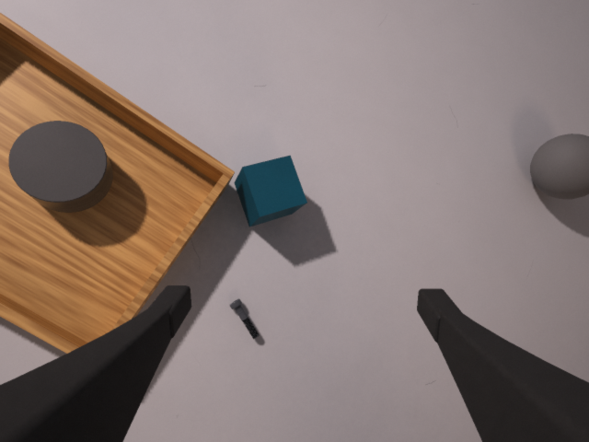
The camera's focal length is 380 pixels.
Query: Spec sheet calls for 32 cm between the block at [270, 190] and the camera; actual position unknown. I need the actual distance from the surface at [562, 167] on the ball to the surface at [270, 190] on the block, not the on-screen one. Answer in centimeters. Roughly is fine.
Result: 25 cm
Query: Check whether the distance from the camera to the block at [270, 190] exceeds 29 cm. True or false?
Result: false
